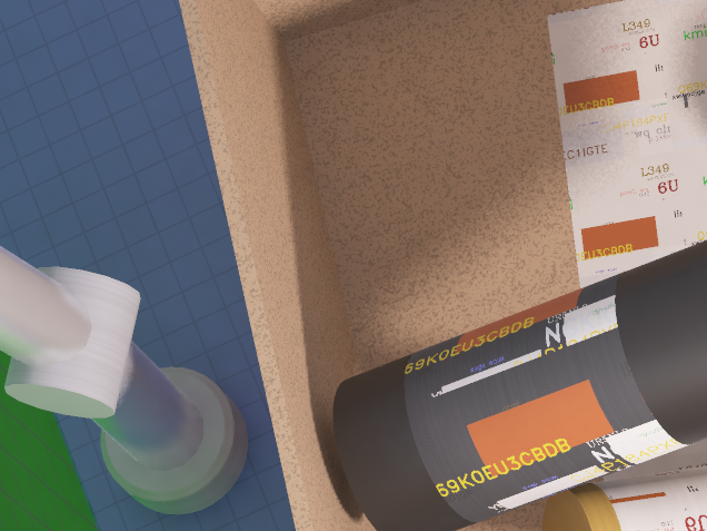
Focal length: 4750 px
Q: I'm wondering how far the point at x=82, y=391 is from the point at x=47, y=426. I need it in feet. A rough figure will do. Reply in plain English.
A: Around 3 ft.
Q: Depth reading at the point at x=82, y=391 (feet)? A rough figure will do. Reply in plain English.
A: 7 ft or so.
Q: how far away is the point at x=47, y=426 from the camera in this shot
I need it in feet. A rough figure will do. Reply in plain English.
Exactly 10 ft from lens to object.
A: According to the information above, 10 ft.
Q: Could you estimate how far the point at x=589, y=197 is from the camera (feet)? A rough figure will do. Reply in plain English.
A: 8 ft from the camera.
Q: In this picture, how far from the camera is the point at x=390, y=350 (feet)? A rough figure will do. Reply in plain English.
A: 8 ft from the camera.
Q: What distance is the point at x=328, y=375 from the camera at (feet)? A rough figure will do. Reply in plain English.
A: It's 8 ft away.
